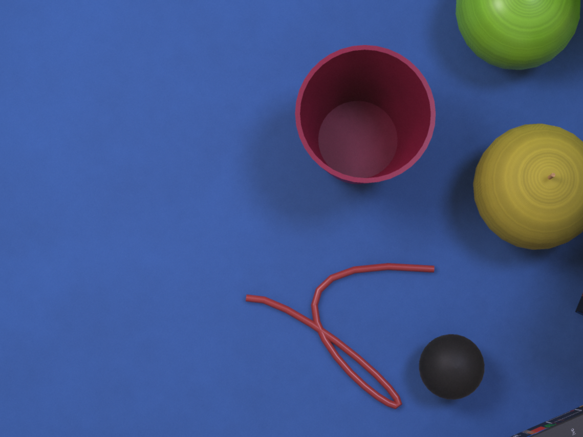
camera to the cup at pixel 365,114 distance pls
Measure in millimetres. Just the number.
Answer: 799
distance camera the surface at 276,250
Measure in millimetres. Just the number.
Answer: 791
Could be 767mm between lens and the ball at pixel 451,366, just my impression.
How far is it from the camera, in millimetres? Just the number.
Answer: 739
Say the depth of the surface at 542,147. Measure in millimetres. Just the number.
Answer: 726
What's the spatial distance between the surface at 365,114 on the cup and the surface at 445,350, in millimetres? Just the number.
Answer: 173
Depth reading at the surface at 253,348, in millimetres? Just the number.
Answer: 783
